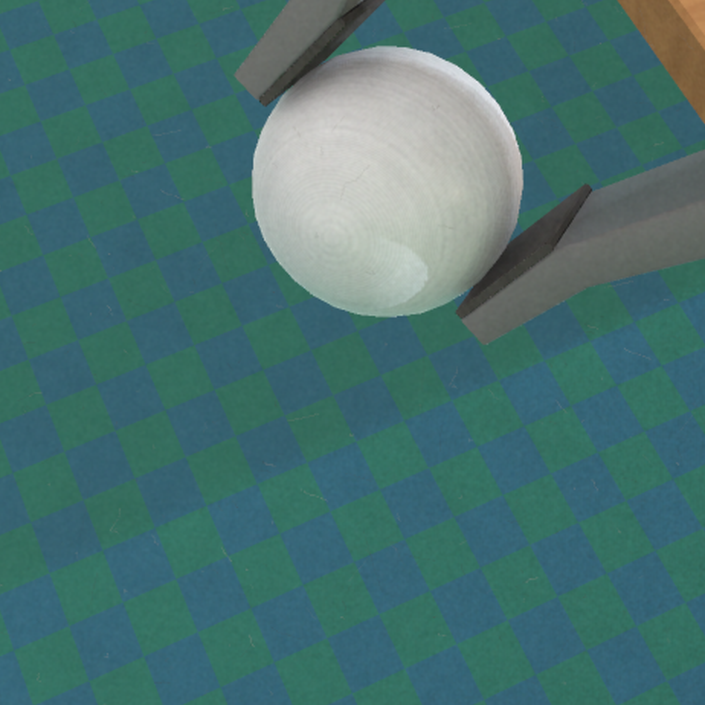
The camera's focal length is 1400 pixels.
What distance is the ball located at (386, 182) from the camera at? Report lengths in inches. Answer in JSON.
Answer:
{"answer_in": 7.9}
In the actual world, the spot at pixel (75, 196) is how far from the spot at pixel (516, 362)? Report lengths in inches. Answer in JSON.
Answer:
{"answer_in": 17.9}
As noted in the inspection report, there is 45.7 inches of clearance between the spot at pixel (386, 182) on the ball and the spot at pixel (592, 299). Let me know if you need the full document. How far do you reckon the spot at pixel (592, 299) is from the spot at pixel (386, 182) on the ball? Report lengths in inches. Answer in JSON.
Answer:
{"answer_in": 45.7}
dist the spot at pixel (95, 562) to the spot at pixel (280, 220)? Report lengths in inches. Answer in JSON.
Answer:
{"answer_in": 41.1}
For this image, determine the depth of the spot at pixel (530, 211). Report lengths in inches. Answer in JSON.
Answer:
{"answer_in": 54.1}
